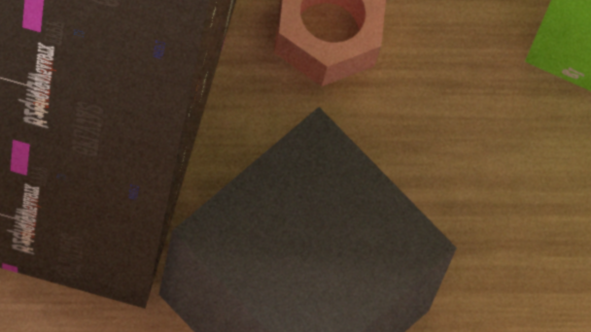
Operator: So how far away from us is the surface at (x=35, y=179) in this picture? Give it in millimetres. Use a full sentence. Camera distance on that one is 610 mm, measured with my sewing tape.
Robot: Along the camera's viewing axis, the surface at (x=35, y=179) is 610 mm out.
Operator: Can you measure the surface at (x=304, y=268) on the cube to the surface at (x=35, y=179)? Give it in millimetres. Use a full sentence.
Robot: Measured point to point, the surface at (x=304, y=268) on the cube and the surface at (x=35, y=179) are 51 mm apart.
